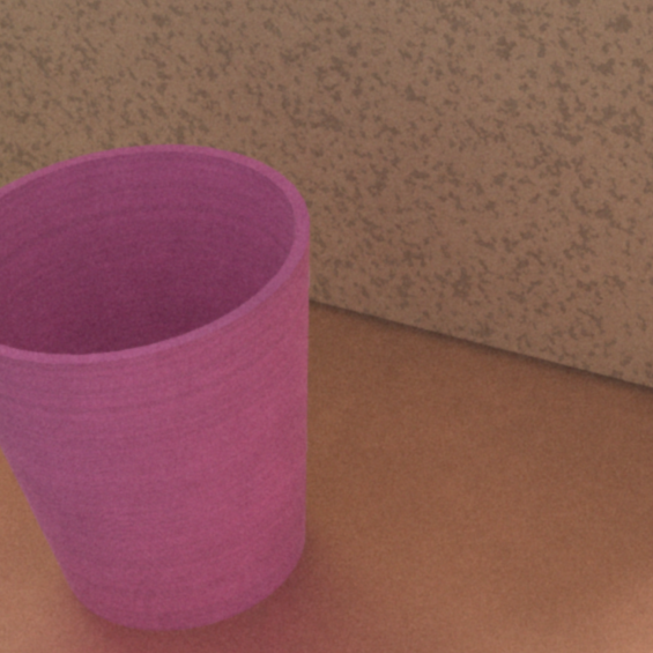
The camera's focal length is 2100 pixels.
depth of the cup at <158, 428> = 0.439 metres.
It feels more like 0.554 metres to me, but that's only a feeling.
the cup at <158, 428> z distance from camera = 0.439 metres.
